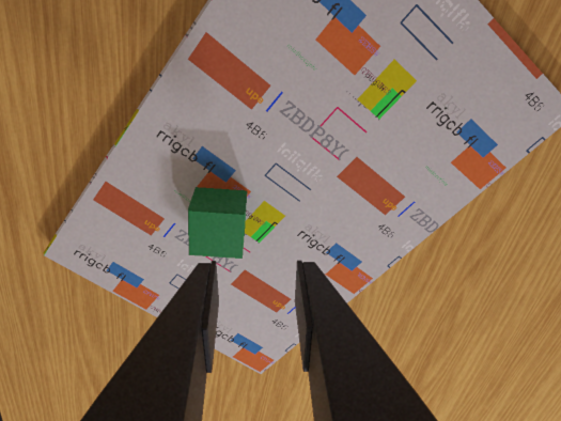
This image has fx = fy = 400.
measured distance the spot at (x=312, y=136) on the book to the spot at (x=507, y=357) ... 187 millimetres
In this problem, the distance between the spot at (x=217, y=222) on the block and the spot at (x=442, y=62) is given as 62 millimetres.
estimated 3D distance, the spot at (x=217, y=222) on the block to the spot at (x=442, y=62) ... 62 millimetres
